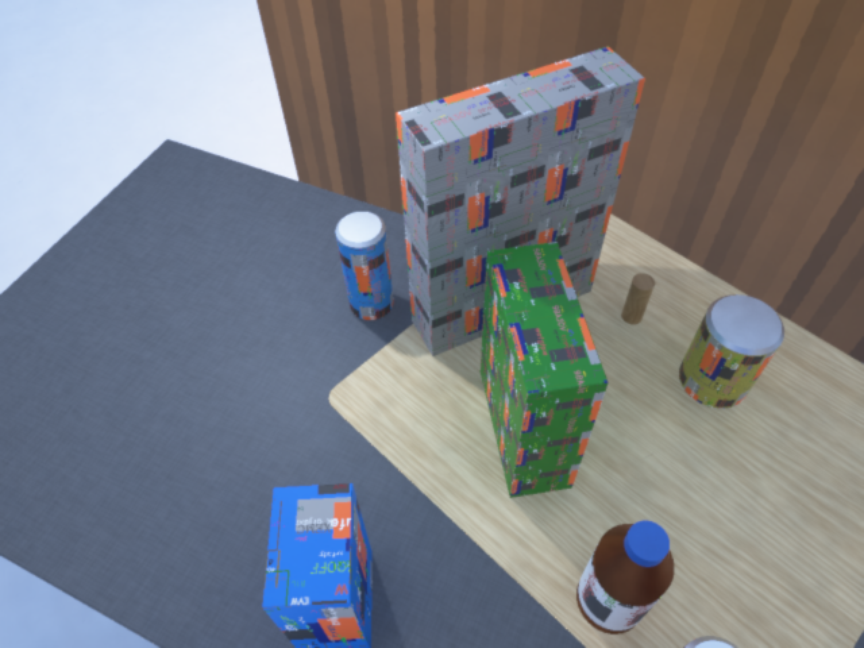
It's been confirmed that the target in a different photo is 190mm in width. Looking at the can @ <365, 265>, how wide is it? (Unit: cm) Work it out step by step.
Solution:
Distance ≈ 75.3 cm
Endpoints: (342, 268), (389, 263)
Span in the image = √((389 - 342)² + (268 - 263)²) = 47 px
Focal length ≈ 690 px
Actual span = distance × span in the image / focal length = 75.3 × 47 / 690 = 5.1 cm
